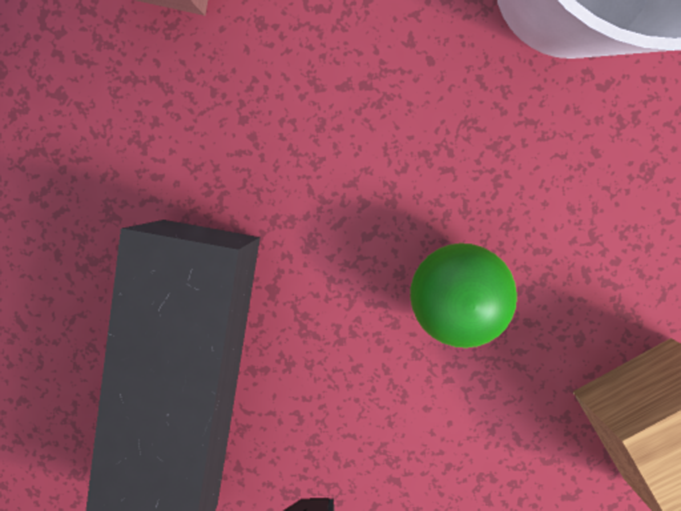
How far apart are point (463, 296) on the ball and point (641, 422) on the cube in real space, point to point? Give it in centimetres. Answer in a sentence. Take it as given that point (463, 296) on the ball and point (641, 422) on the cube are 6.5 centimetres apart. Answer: The vector from point (463, 296) on the ball to point (641, 422) on the cube has a length of 6.5 centimetres.
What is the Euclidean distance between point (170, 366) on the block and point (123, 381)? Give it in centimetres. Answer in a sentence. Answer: Measured in 3D, the distance from point (170, 366) on the block to point (123, 381) is 1.6 centimetres.
